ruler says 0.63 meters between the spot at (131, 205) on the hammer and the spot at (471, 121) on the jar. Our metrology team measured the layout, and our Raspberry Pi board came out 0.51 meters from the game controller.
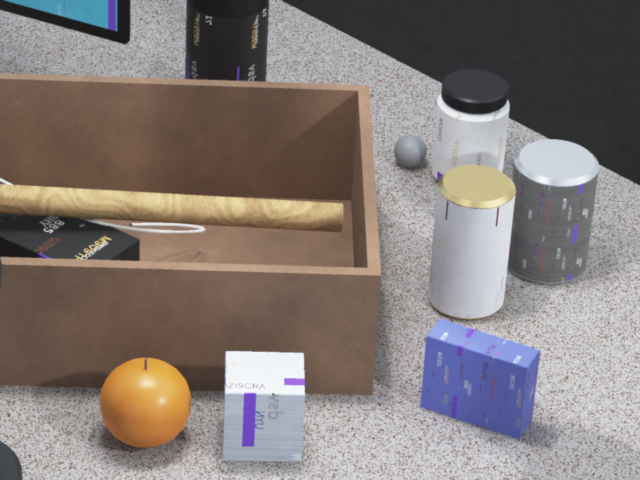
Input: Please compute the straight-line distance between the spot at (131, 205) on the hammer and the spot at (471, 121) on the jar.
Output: 0.63 meters
